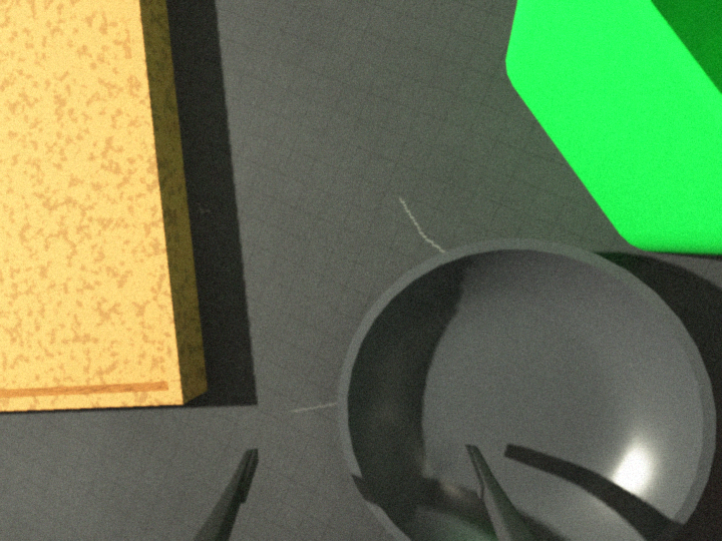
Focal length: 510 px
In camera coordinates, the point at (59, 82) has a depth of 7 in.
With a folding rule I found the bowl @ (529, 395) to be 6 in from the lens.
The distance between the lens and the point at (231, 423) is 7 in.
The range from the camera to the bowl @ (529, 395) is 6 in.
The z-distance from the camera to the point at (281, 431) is 7 in.
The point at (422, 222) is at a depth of 6 in.
